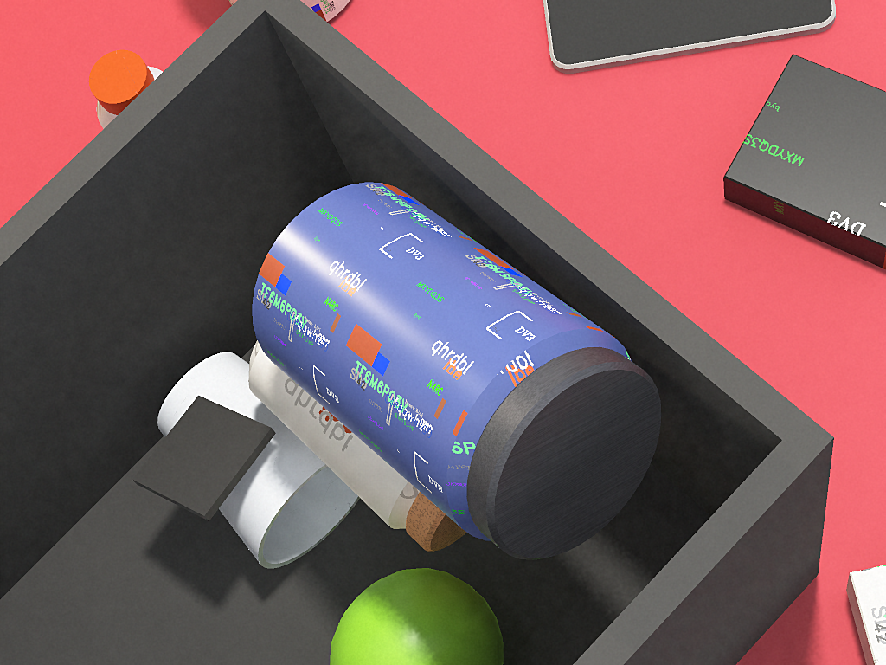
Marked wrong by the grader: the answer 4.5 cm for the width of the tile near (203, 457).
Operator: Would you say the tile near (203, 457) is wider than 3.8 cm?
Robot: Yes
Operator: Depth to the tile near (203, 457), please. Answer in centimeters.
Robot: 79.8 cm
